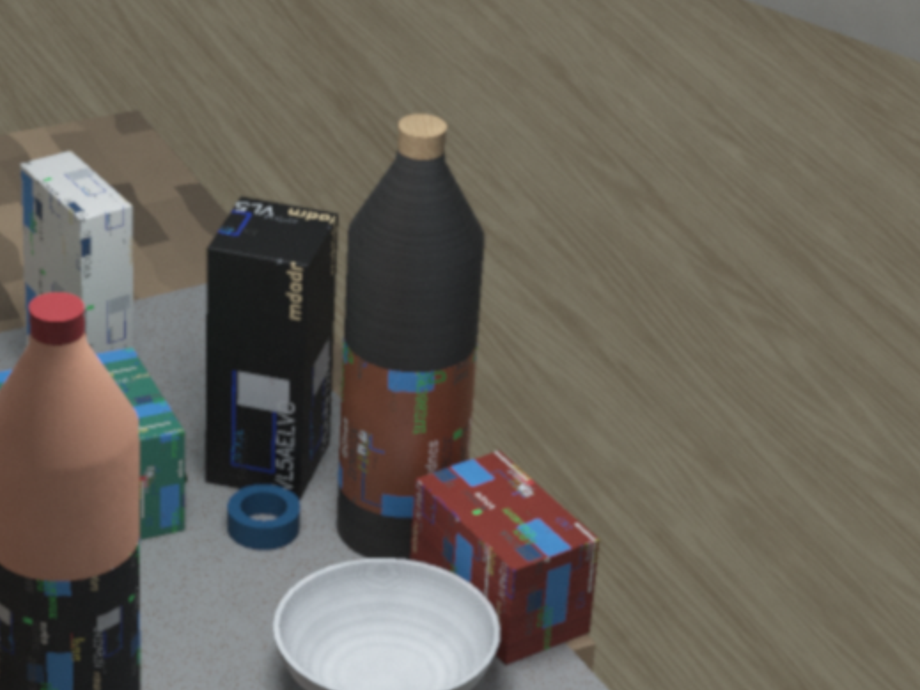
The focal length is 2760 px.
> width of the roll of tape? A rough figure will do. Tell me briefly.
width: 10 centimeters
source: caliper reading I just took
Using the given value, 10 centimeters.
